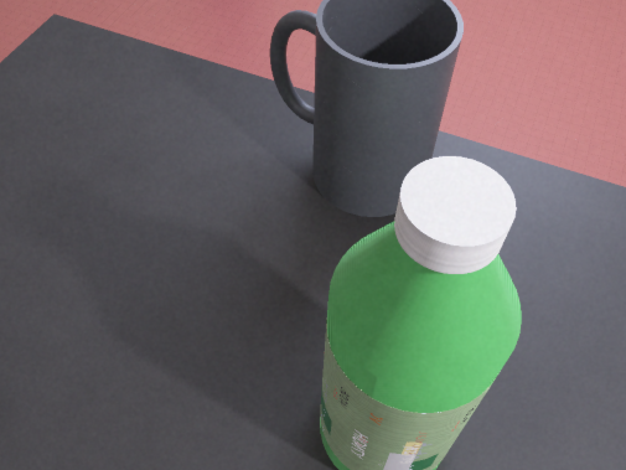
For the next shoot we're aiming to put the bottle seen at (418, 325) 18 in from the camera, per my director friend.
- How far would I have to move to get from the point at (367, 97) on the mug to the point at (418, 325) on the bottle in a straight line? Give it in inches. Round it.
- 6 in.
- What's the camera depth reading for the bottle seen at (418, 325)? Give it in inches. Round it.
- 7 in.
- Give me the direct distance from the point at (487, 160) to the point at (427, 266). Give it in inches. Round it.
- 10 in.
